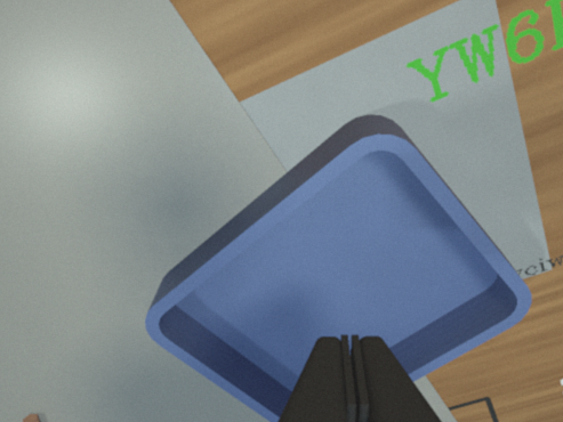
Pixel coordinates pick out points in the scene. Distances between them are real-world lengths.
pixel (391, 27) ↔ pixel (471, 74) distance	3.2 cm
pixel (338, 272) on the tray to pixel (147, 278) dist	8.2 cm
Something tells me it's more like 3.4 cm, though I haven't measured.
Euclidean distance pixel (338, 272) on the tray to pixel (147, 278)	8.2 cm
